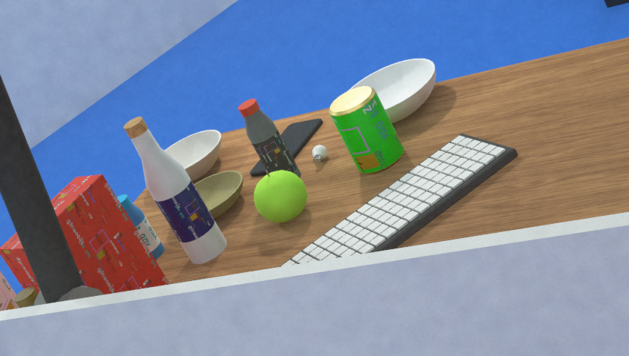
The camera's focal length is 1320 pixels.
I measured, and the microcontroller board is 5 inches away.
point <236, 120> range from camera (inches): 185
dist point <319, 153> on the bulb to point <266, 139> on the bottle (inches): 4
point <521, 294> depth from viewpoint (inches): 47
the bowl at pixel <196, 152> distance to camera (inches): 90
